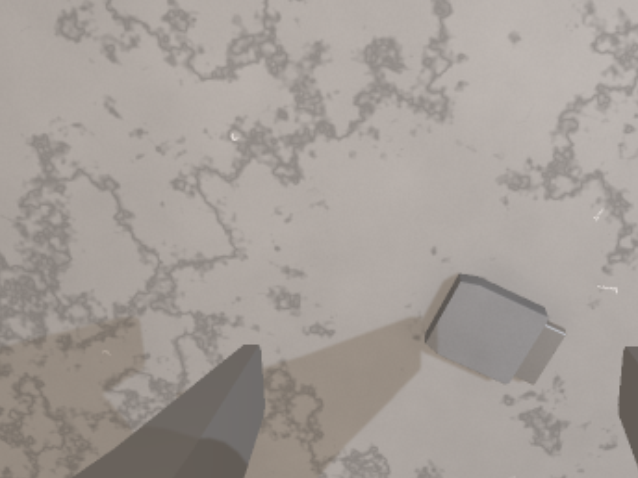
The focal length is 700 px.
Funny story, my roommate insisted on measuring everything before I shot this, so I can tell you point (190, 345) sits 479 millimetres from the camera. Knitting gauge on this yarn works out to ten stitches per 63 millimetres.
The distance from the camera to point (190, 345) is 479 millimetres.
